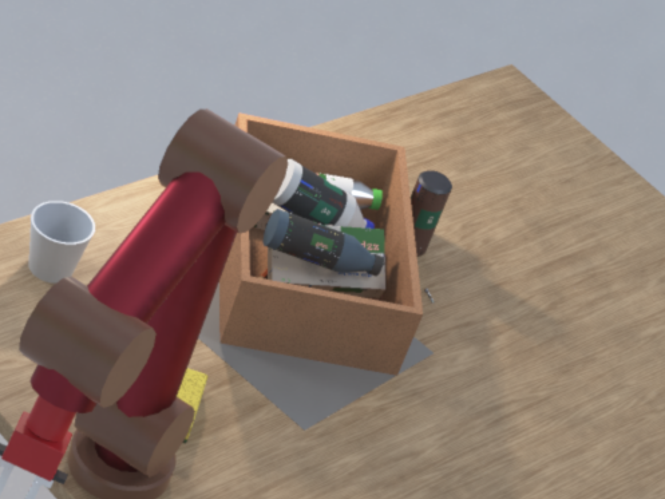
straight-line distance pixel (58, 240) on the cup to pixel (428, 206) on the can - 0.56 metres
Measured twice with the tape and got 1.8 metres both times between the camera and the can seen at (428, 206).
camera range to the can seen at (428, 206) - 1.8 metres
